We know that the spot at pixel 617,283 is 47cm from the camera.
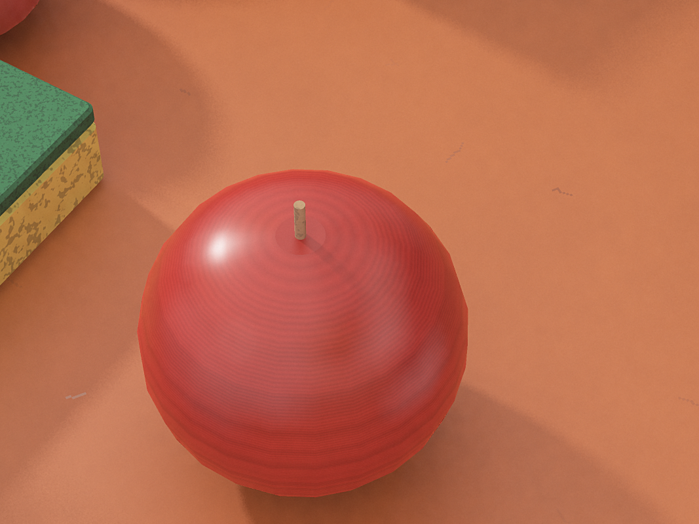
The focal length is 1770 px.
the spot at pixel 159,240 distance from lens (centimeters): 48
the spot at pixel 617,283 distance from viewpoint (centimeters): 47
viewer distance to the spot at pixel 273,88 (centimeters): 52
